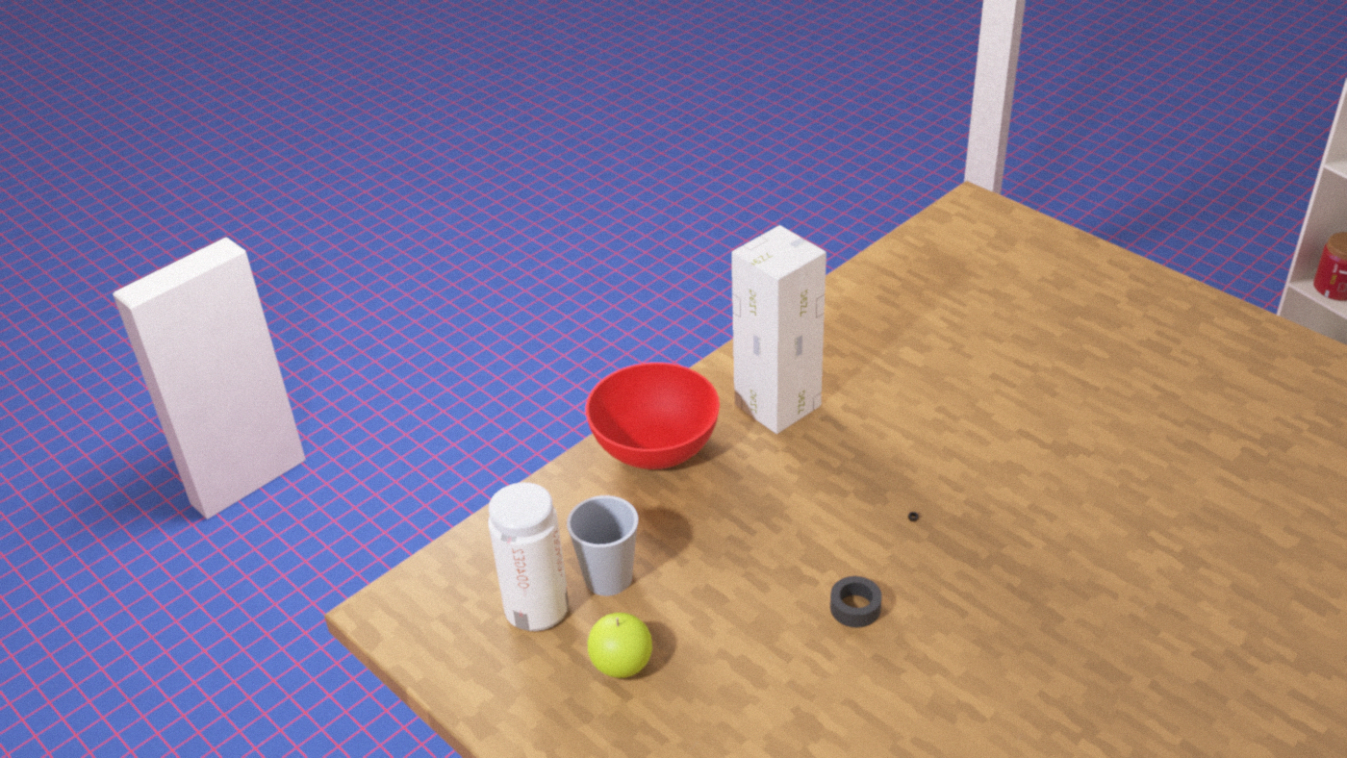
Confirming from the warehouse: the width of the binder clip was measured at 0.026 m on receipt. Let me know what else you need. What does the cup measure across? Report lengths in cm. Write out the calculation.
Distance from the camera ≈ 134.1 cm
Endpoints: (572, 545), (634, 545)
Size in pixels = 634 - 572 = 62 px
Focal length ≈ 1410 px
Real size = distance from the camera · size in pixels / focal length = 134.1 · 62 / 1410 = 5.9 cm
